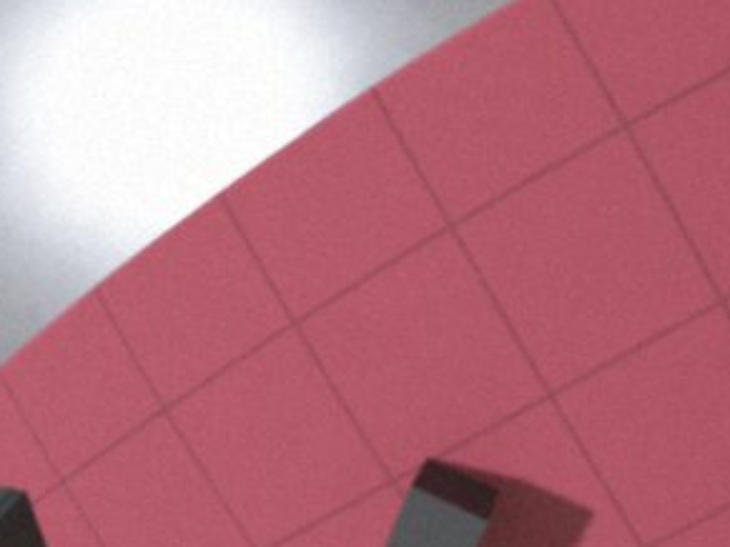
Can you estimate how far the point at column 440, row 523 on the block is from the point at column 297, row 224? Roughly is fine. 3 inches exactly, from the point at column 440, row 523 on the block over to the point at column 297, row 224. 3 inches
